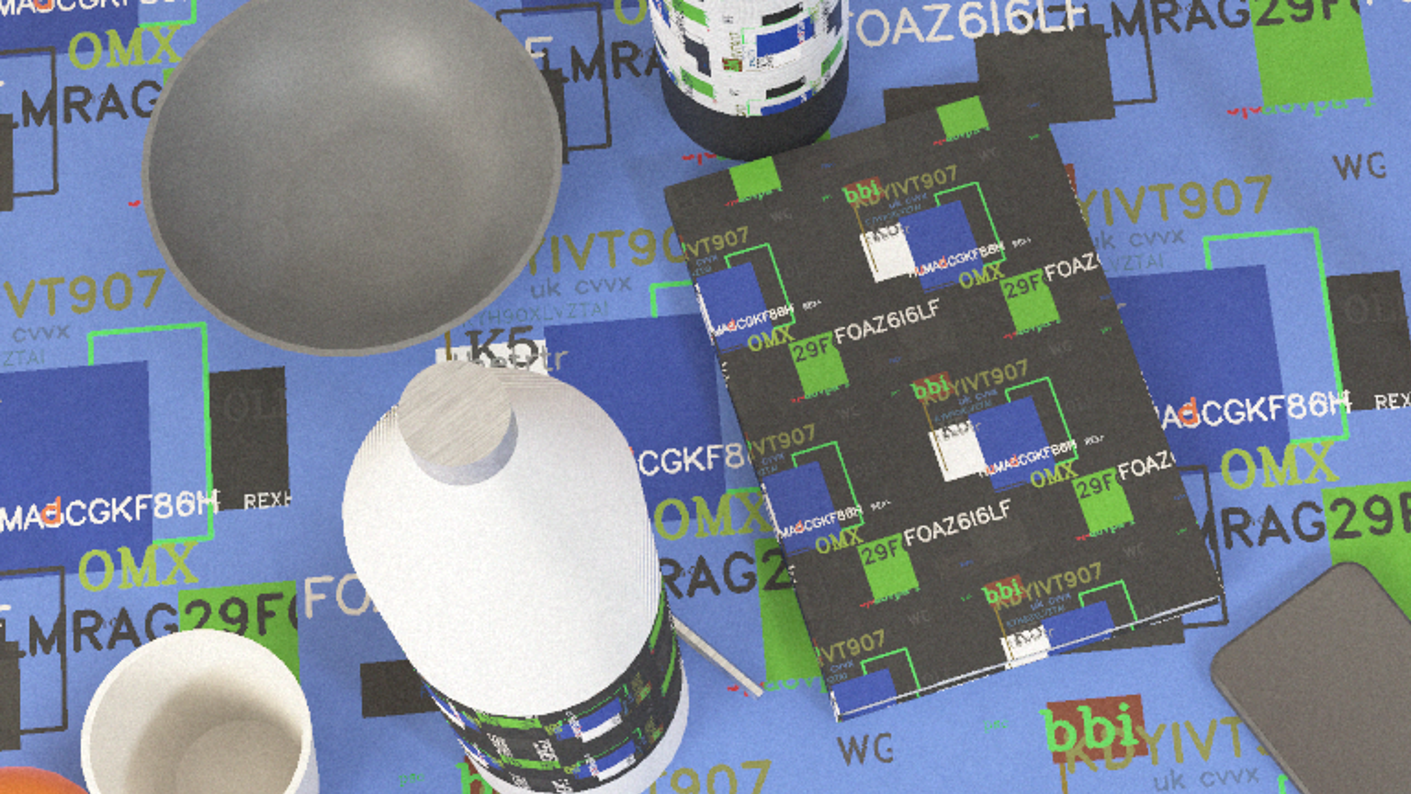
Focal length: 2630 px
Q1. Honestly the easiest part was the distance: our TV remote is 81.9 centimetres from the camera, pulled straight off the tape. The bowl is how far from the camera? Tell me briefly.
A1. Around 105.1 centimetres.

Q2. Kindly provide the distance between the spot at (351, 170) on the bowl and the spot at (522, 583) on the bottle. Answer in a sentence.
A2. It comes to 36.8 centimetres.

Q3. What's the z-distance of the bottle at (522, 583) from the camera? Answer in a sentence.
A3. The camera is 74.6 centimetres from the bottle at (522, 583).

